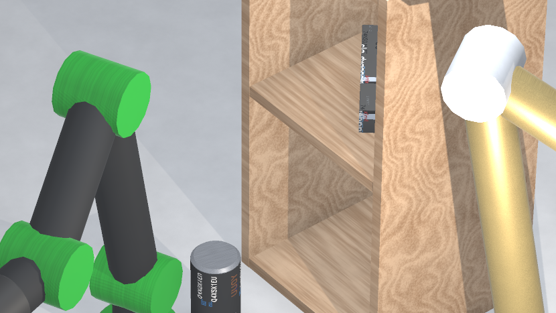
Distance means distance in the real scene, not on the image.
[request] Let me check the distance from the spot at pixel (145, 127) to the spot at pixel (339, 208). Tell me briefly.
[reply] Estimated: 34 centimetres.
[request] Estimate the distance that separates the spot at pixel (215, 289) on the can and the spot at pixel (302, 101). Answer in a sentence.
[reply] That's roughly 27 centimetres.
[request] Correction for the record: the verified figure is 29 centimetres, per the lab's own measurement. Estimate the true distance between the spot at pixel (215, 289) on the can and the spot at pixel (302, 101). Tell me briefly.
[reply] 29 centimetres, as you mentioned.
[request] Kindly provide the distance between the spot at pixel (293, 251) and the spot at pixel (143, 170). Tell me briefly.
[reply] 30 centimetres
